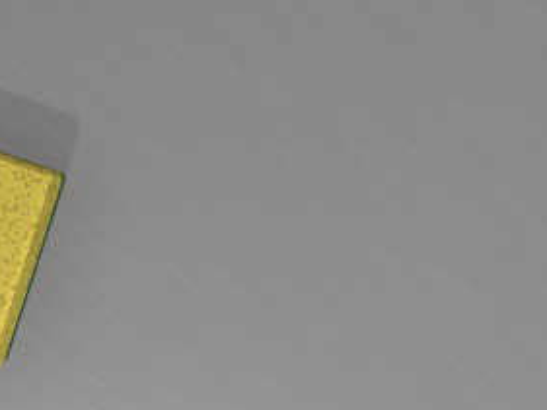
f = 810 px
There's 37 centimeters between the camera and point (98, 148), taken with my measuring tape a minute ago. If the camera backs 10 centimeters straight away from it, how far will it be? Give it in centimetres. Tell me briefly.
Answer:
It works out to 47 centimeters.
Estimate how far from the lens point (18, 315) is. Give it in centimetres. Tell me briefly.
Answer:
The camera is 36.3 centimeters from point (18, 315).
